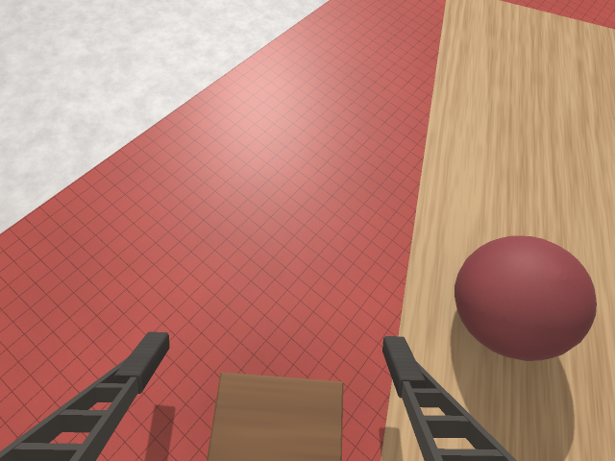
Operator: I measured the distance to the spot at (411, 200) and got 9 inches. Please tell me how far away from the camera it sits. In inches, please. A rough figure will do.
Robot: 9 inches
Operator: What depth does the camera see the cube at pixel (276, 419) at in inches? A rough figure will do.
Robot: 5 inches
